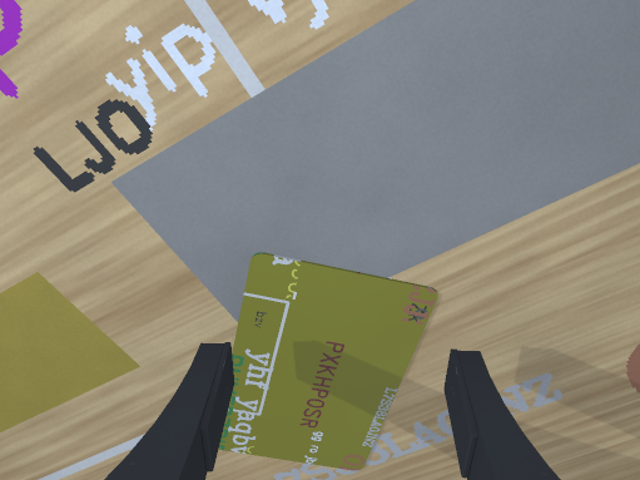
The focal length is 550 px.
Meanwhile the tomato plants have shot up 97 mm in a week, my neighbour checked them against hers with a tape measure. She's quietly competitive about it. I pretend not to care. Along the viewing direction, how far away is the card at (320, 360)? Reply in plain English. Its depth is about 170 mm.
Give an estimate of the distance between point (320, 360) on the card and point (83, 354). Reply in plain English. roughly 73 mm
